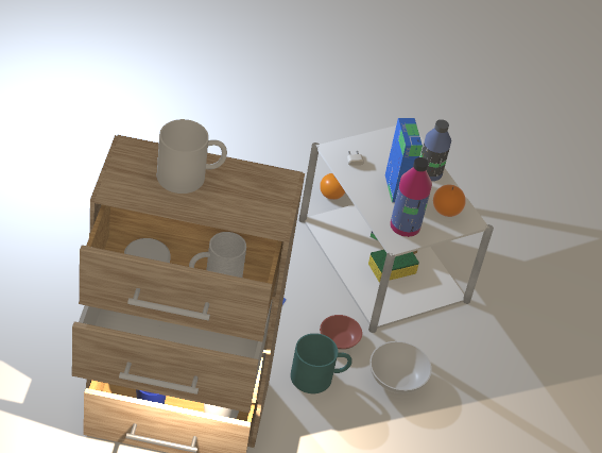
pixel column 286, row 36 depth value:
12.8 feet
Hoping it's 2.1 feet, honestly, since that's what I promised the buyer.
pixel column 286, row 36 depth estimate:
12.8 feet
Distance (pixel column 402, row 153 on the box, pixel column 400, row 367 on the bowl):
1.6 feet
